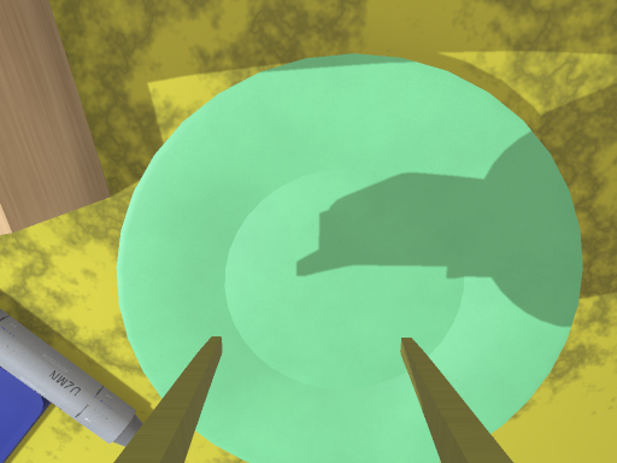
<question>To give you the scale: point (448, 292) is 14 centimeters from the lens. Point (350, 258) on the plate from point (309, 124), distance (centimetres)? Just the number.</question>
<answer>5</answer>
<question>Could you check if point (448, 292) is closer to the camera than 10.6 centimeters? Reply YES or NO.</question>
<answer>NO</answer>
